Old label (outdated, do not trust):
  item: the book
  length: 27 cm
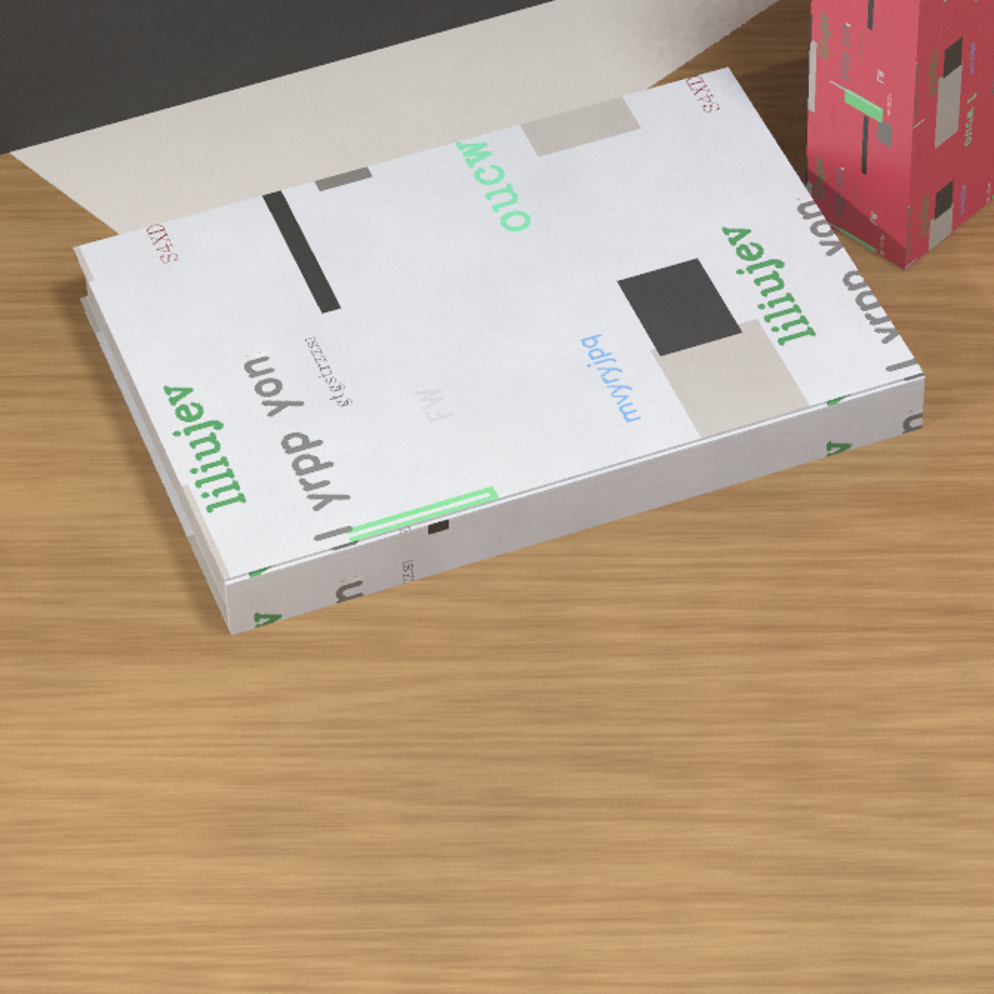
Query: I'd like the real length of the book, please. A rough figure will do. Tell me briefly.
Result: The longest visible dimension of the book is 19 cm.
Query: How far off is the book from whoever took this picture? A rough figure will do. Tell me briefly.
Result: The depth of the book is 114 cm.
